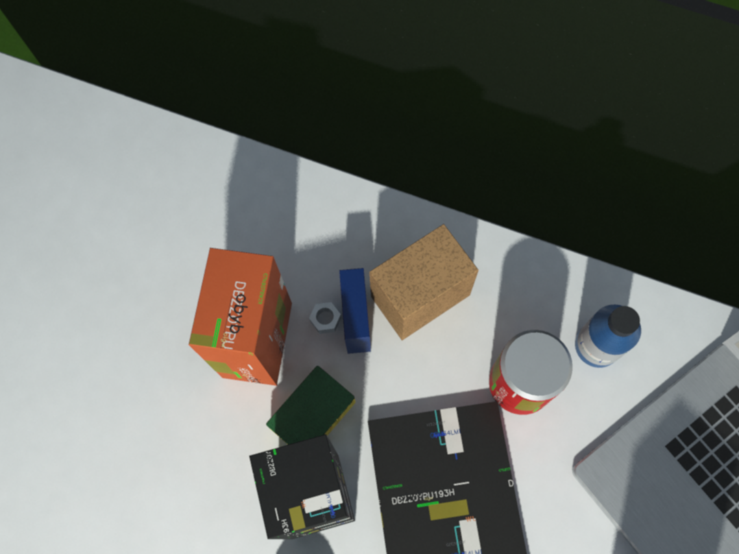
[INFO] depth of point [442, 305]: 93 cm
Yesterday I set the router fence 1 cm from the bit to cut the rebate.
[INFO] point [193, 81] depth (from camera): 163 cm
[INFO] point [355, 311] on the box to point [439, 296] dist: 9 cm
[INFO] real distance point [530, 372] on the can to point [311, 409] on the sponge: 24 cm
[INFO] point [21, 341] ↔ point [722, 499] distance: 82 cm
